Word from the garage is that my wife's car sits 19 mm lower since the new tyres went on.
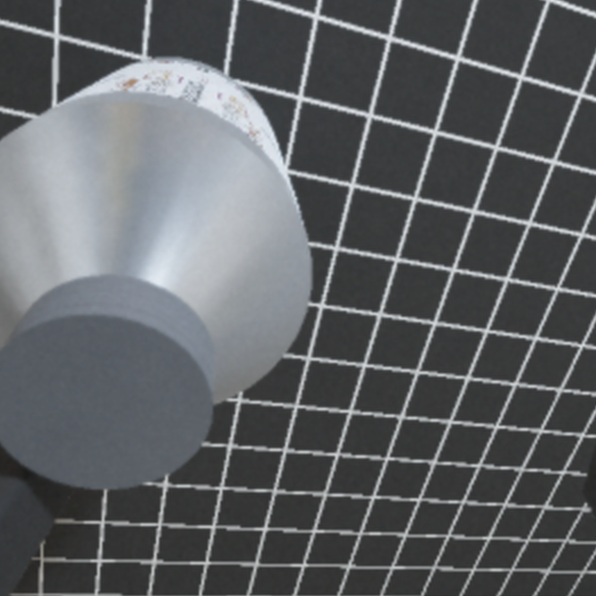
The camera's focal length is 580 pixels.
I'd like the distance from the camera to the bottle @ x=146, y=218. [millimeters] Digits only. 99
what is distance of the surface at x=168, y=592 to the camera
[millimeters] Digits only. 312
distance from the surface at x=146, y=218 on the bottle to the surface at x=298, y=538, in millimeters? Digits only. 251
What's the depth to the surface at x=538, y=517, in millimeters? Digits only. 319
